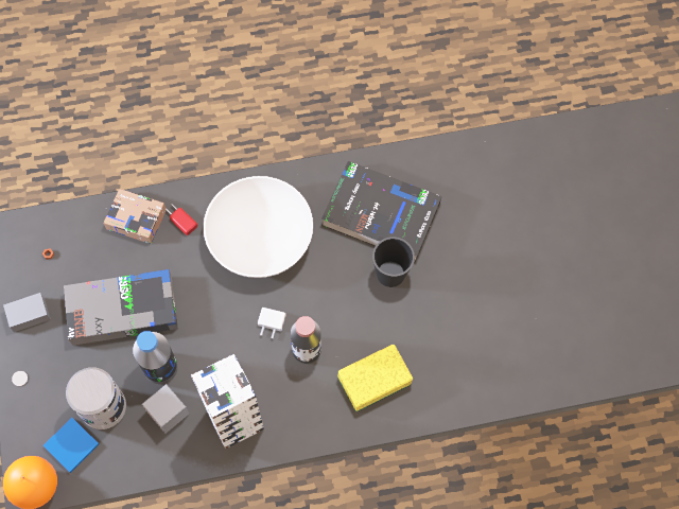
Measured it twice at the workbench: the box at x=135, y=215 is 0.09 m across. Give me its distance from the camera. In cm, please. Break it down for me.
Real span = 9.0 cm (your figure)
Edge pixels: (111, 208), (159, 224)
Apparent span = sqrt((159 - 111)^2 + (224 - 208)^2) = 51 px
Focal length: about 1080 px
Distance from the camera = focal length * real span / apparent span = 1080 * 9.0 / 51 = 190.6 cm
